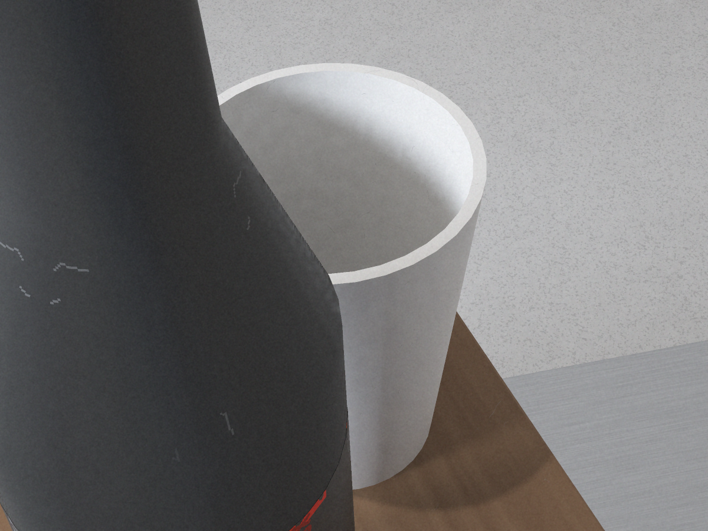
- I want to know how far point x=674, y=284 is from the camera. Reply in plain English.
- Its depth is about 141.1 cm.
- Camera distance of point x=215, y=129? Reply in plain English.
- It's roughly 15.8 cm from the lens.
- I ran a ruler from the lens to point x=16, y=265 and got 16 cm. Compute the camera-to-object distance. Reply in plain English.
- No need to estimate: it's 16 cm.
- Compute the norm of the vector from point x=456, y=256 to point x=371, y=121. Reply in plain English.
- 5.3 cm
